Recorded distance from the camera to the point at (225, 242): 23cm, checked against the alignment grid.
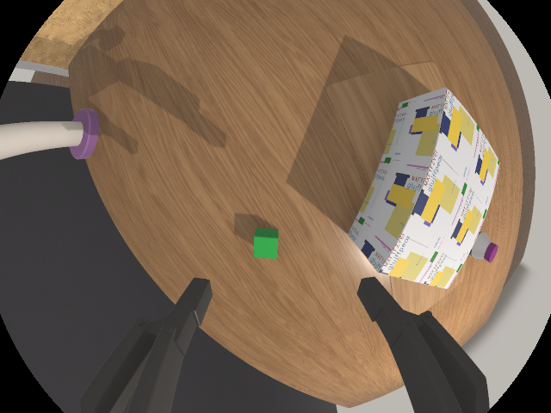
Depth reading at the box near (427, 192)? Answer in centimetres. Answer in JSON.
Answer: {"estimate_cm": 11.9}
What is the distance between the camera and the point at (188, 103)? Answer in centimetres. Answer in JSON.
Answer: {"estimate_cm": 18.3}
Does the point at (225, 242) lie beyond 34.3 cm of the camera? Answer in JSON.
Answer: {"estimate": false}
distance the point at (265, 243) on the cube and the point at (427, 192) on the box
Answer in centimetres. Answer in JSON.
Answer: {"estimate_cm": 17}
